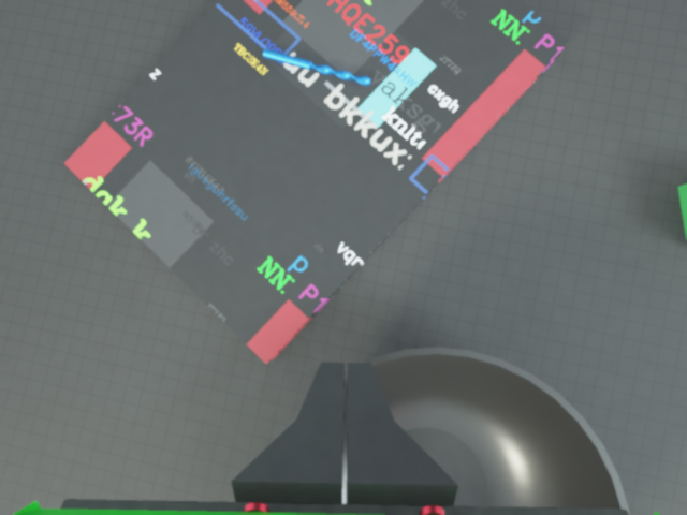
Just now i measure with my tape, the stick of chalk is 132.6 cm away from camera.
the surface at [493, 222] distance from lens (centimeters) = 28.4
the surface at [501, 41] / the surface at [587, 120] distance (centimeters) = 6.8
